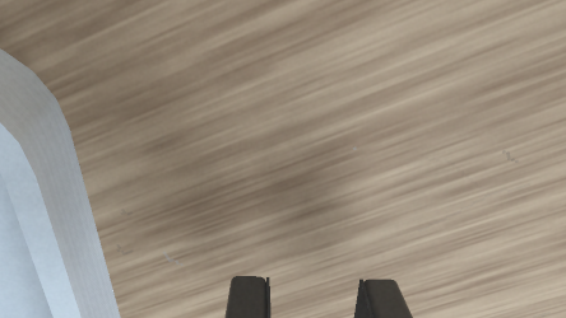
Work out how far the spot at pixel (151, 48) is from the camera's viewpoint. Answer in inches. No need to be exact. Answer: About 4 inches.
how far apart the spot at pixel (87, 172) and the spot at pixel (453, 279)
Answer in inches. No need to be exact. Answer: About 3 inches.
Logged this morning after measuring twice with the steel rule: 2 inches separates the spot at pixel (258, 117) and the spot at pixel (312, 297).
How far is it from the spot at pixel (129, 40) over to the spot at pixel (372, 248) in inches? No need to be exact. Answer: About 3 inches.
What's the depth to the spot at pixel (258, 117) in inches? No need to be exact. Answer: About 4 inches.
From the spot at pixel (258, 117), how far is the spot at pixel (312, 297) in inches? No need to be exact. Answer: 2 inches.
